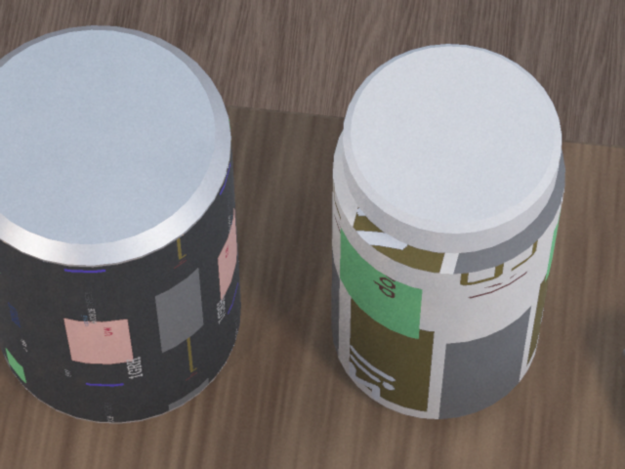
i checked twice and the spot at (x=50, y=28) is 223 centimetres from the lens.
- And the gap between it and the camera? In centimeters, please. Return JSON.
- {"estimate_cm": 223}
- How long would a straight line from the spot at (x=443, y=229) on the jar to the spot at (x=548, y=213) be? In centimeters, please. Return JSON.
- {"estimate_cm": 5}
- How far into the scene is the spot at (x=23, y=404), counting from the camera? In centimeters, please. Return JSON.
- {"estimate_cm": 107}
